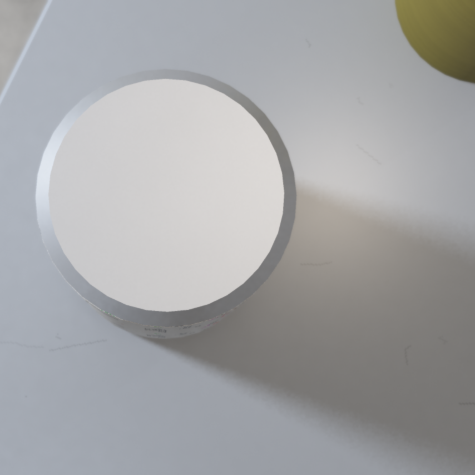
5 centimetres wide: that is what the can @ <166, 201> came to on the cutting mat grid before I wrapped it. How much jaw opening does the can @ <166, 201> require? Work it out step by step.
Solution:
Real span = 5.0 cm (as stated)
Answer: 5.0 cm
